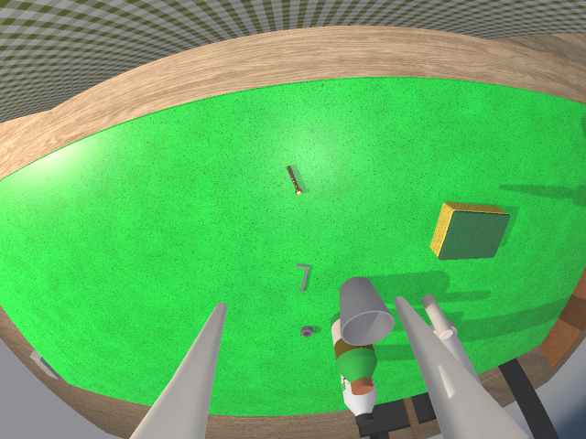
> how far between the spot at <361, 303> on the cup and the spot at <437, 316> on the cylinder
Approximately 15.2 cm.
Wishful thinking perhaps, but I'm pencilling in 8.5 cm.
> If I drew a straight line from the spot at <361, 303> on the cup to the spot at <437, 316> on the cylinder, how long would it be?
Approximately 15.2 cm.
